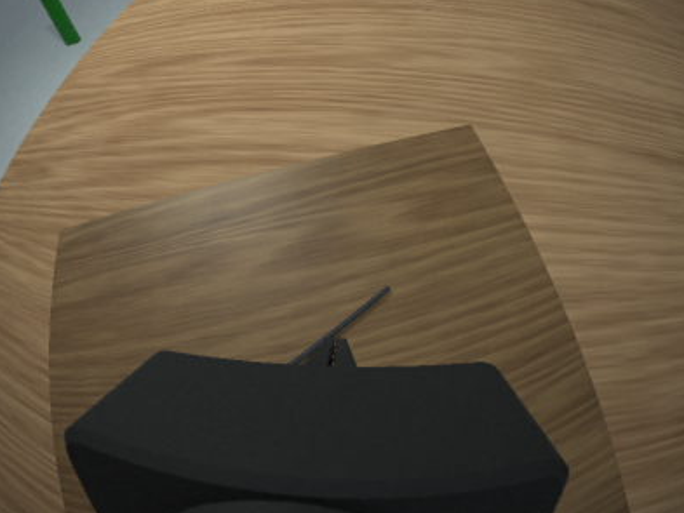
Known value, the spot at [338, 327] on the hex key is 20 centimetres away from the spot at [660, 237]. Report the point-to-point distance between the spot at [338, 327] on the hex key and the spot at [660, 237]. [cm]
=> 20 centimetres
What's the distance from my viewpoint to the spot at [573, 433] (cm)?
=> 13.6 centimetres
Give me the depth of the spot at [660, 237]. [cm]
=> 16.6 centimetres
